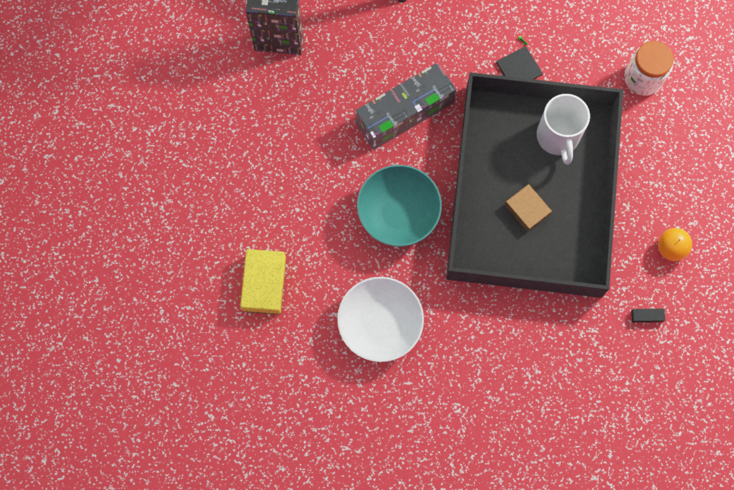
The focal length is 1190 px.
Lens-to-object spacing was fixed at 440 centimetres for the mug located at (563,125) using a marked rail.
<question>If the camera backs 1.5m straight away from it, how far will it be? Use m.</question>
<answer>5.9m</answer>
